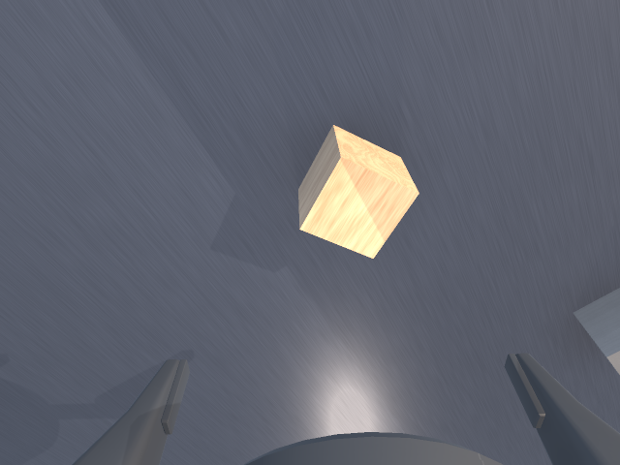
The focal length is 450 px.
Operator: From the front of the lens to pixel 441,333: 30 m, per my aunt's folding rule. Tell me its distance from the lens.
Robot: About 30.4 centimetres, going by the photo. Is 30 m a typo?
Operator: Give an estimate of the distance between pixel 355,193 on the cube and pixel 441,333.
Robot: 15.4 centimetres.
